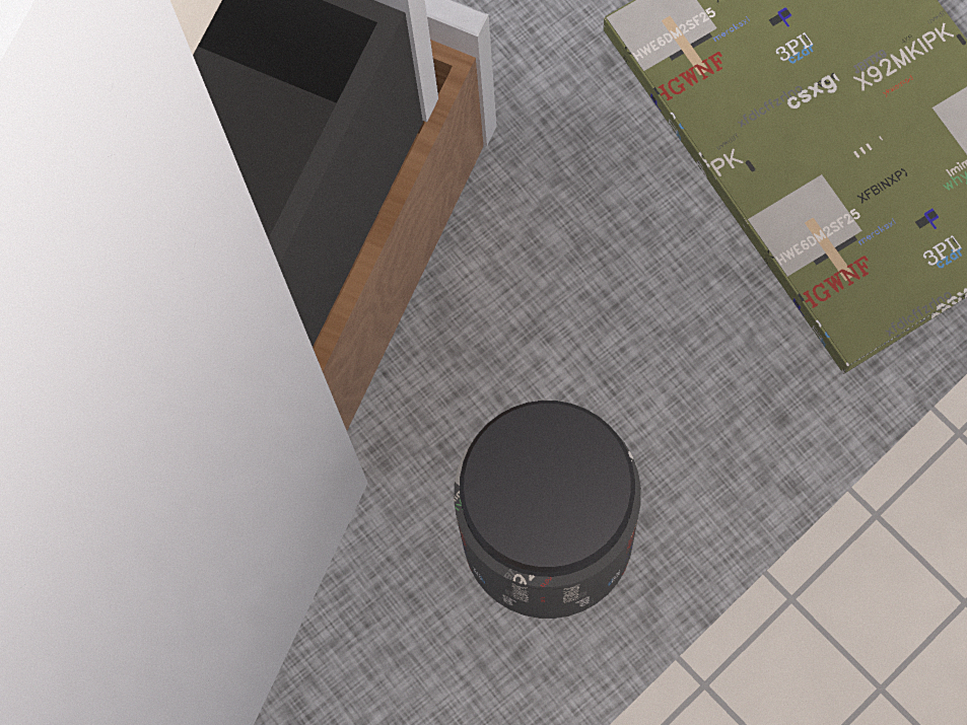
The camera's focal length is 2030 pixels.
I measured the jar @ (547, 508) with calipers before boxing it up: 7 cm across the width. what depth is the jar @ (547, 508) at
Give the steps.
Actual size: about 7.0 cm (given)
Opposite edges: (455, 509), (639, 509)
Size in the image = 639 - 455 = 184 px
Distance = focal length * actual size / size in the image = 2030 * 7.0 / 184 = 77.2 cm
